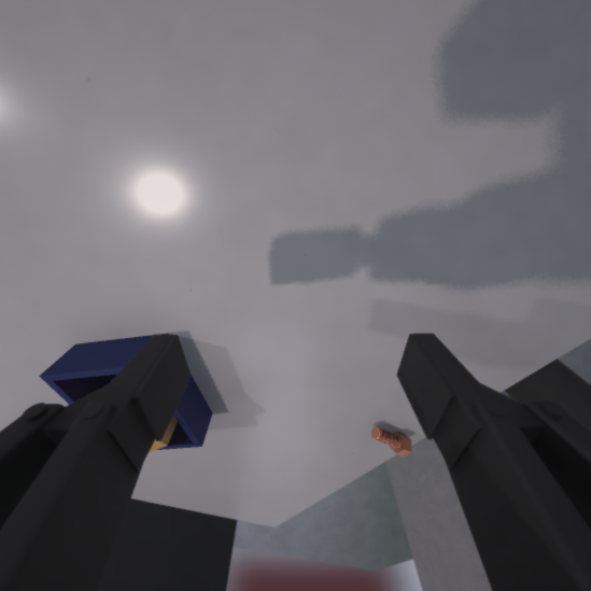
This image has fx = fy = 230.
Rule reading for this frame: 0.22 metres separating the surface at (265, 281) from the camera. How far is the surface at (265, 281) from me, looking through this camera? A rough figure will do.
0.22 metres from the camera.

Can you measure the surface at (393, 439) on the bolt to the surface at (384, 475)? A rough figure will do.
Straight line: 3.66 metres.

